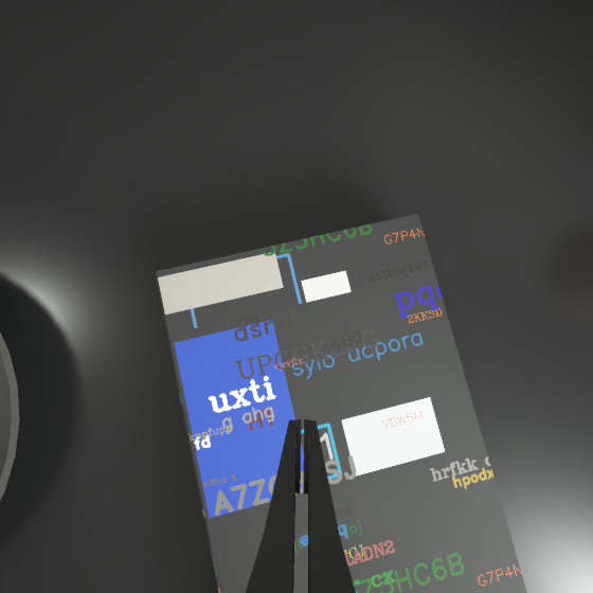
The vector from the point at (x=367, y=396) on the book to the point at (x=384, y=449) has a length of 0.9 inches.
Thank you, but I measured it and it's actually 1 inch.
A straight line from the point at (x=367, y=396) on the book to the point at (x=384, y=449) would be 1 inch long.
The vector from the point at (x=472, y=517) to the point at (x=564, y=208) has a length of 7 inches.
